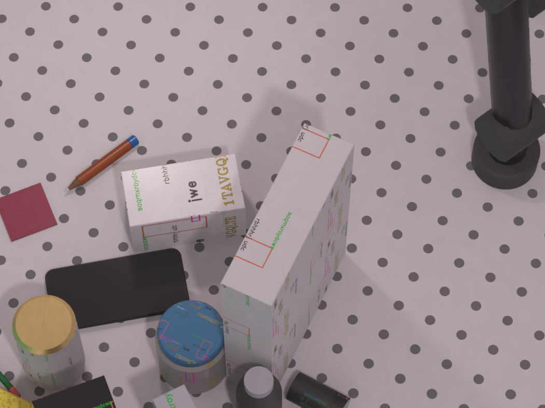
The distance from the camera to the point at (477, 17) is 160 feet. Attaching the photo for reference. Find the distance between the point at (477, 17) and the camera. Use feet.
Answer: I think there's been a mix-up: it looks like 7.9 feet, not 160 feet.
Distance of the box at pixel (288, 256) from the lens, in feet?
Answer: around 6.5 feet
